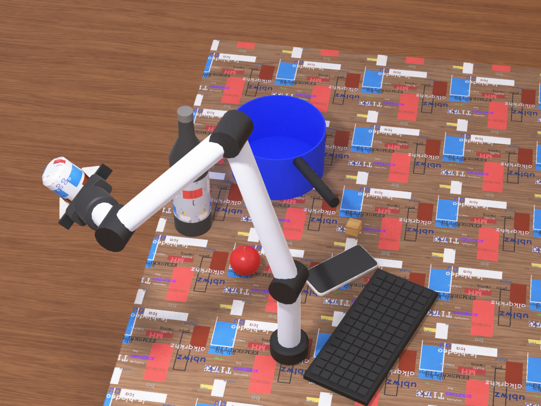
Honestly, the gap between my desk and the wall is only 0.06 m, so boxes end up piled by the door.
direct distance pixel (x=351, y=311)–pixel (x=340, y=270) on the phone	0.11 m.
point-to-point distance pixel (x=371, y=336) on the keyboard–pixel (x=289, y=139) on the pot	0.58 m.
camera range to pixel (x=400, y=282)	2.77 m.
